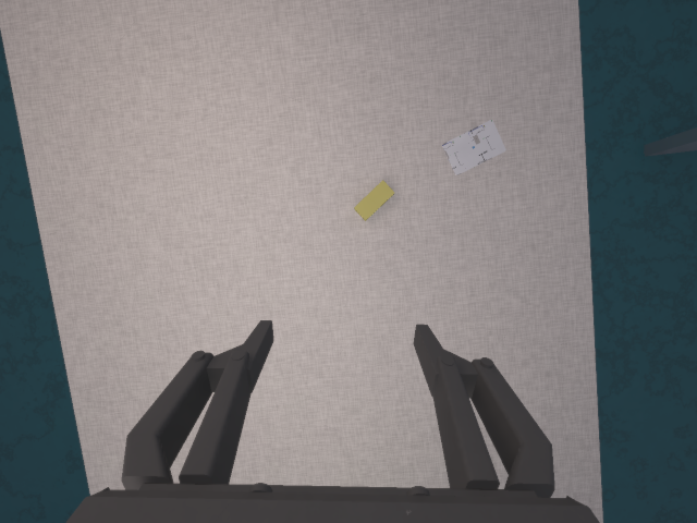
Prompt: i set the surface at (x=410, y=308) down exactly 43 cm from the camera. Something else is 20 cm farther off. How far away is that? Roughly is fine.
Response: 63 cm

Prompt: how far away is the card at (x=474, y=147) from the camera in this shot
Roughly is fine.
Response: About 41 cm

